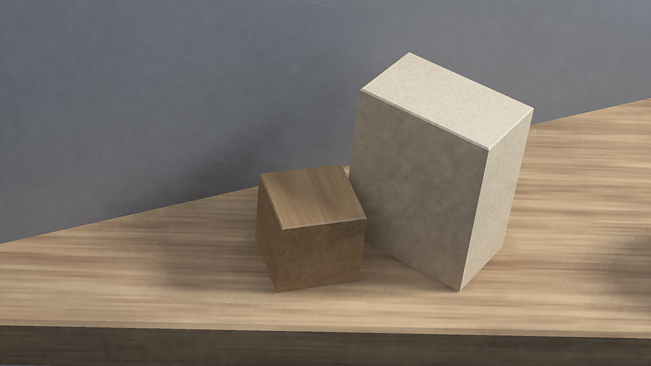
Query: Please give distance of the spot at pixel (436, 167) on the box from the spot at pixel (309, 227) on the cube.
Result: About 64 mm
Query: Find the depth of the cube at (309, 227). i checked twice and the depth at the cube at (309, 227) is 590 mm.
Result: 590 mm
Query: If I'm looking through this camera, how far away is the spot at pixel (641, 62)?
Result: About 742 mm
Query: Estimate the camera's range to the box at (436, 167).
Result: About 591 mm
